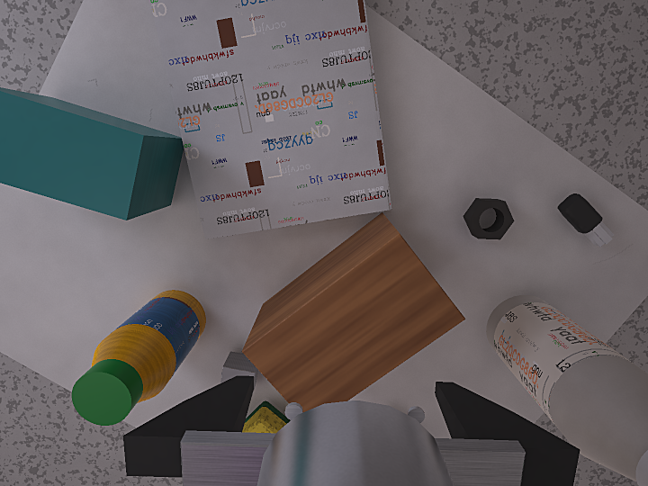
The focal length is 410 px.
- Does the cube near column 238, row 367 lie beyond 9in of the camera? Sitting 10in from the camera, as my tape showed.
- Yes.
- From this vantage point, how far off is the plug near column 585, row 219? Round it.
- 9in.
